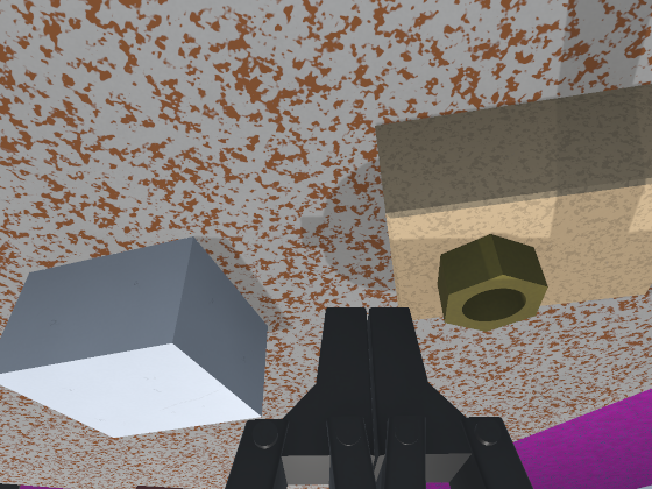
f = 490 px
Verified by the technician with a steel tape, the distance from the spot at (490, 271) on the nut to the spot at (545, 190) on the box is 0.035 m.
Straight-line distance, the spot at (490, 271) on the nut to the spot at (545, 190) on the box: 0.035 m.
